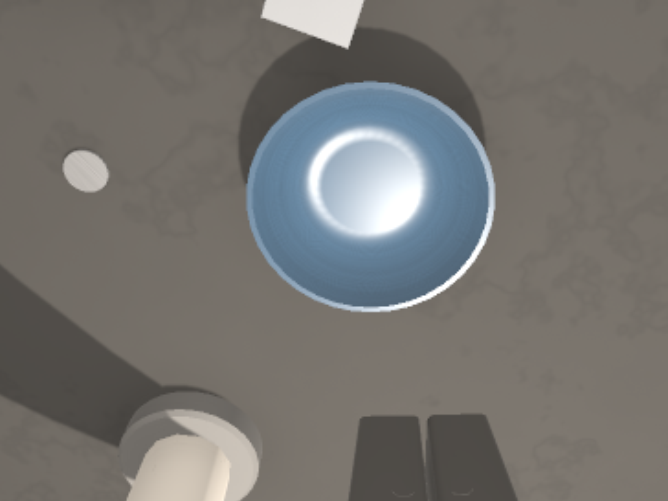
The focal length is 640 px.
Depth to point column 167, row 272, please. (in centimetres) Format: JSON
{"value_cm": 37.4}
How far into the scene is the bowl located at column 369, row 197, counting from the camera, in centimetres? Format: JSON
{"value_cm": 34.2}
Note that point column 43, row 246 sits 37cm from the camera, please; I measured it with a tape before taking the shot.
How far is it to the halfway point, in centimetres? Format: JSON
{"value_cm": 18.5}
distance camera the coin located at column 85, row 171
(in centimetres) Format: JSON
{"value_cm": 34.6}
